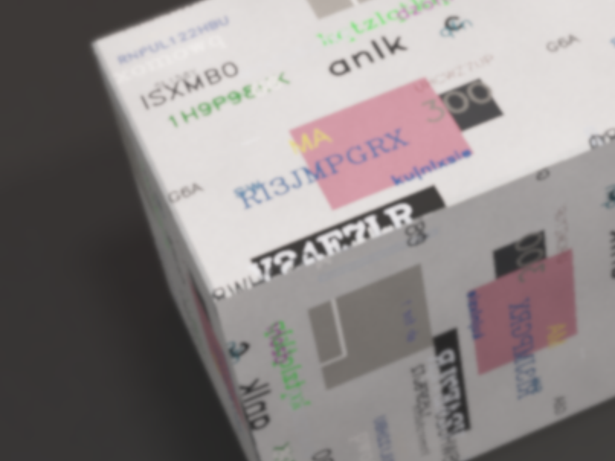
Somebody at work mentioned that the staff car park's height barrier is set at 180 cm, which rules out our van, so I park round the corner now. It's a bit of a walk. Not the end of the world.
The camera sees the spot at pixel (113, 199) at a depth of 40.8 cm.
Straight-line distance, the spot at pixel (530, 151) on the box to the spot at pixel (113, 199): 12.8 cm.
